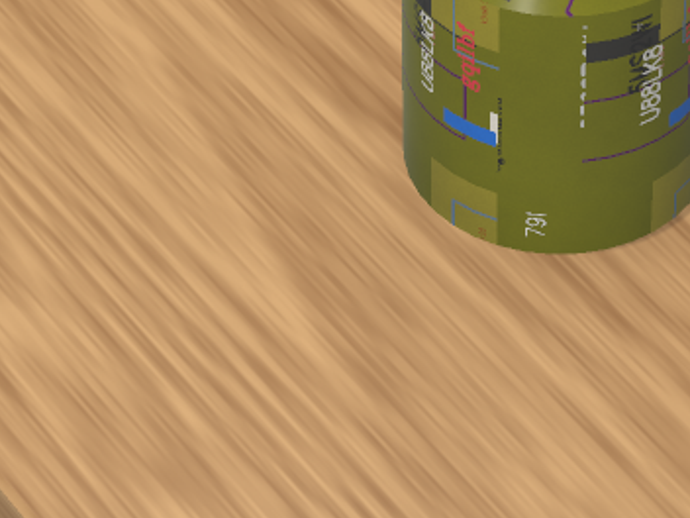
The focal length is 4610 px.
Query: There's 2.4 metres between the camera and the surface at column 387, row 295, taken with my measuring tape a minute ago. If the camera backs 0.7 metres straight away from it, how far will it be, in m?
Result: 3.1 metres
